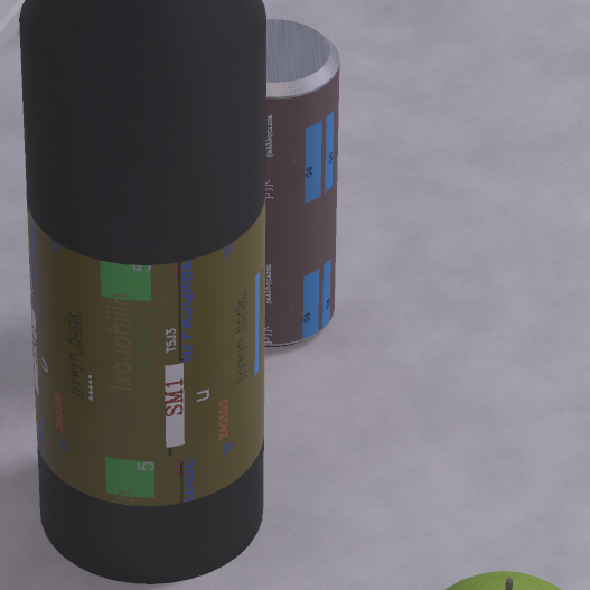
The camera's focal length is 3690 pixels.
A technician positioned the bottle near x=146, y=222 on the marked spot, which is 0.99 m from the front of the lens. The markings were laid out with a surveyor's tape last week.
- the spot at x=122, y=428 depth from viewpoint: 1.04 m
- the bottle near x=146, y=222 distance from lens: 0.99 m
